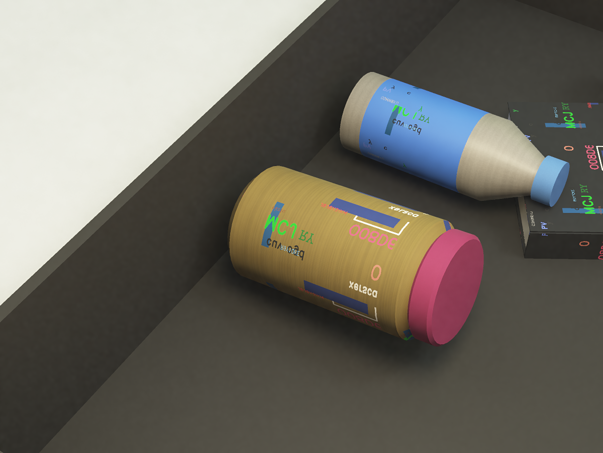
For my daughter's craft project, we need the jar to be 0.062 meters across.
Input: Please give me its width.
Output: It's about 0.07 meters across.
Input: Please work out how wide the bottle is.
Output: Somewhere near 0.054 meters.
